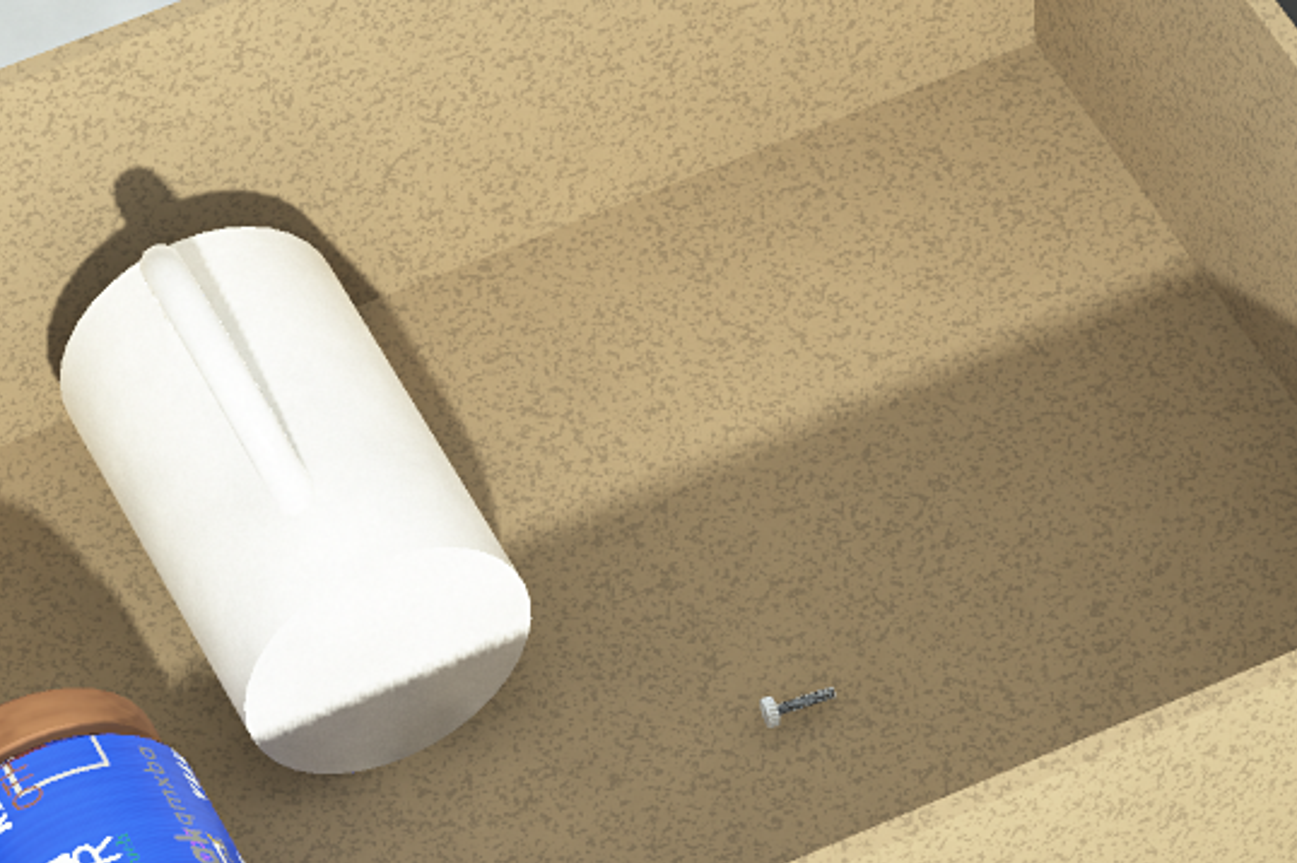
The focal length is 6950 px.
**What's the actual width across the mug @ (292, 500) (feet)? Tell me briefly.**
0.2 feet wide.

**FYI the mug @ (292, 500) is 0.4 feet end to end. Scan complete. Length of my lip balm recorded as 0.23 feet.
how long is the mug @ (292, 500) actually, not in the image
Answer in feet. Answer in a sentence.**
It's 0.4 feet long.

